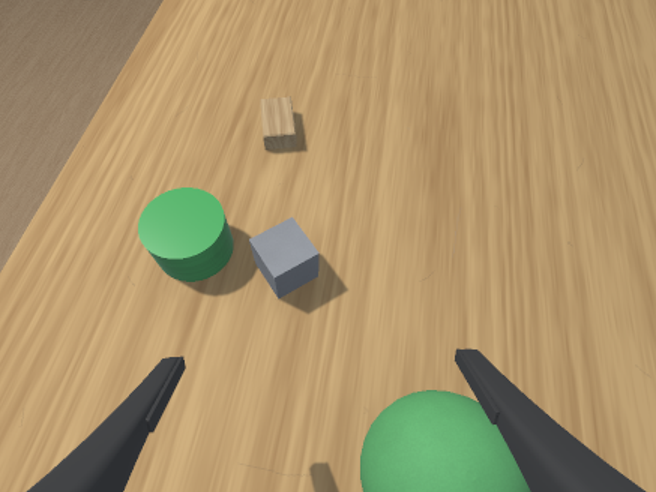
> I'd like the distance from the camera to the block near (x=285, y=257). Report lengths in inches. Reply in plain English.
It's about 8.1 inches away.
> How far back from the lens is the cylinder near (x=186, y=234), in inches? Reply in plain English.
8.3 inches, roughly.
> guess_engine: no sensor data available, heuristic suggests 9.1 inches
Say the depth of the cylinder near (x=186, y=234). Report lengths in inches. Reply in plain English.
Roughly 8.3 inches.
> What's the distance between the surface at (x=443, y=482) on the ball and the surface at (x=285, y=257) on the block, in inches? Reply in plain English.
That's roughly 5.1 inches.
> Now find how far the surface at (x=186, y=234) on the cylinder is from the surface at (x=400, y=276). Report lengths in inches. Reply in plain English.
Roughly 5.1 inches.
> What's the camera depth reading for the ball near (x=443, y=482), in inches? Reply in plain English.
Roughly 4.8 inches.
